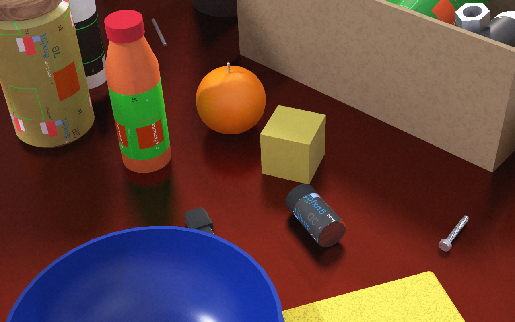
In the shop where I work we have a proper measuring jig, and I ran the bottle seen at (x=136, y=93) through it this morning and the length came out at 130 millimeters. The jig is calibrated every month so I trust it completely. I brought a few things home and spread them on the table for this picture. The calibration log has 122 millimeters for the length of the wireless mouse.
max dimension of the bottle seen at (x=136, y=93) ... 130 millimeters.
